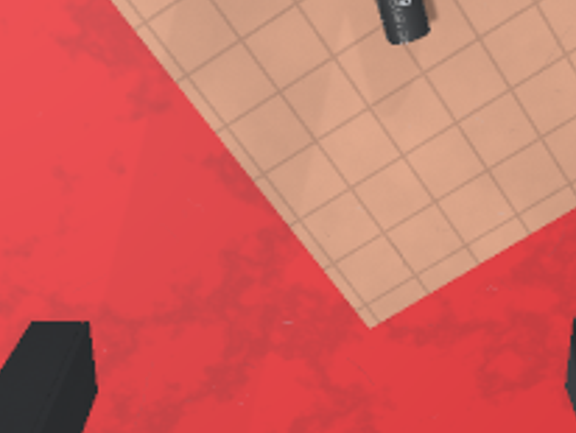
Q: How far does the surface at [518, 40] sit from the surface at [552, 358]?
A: around 19 centimeters
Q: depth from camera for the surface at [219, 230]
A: around 46.2 centimeters
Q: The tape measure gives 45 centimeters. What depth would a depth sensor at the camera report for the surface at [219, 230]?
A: 45 centimeters
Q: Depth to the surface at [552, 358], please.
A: around 48.7 centimeters
